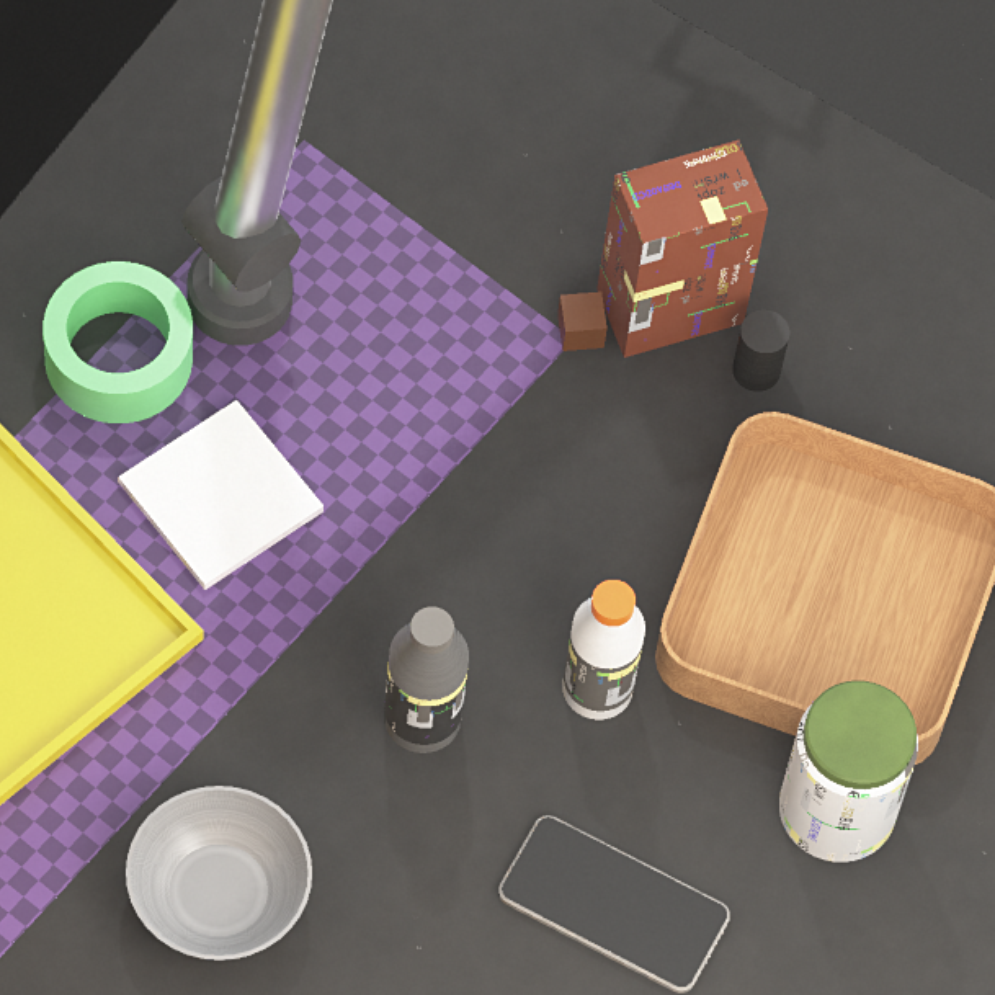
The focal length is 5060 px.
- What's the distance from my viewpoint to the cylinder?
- 3.69 metres.
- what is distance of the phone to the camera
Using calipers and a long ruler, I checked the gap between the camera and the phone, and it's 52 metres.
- Roughly 3.56 metres. The 52 metres figure must have the wrong number or unit.
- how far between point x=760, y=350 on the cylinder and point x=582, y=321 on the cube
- 0.14 metres.
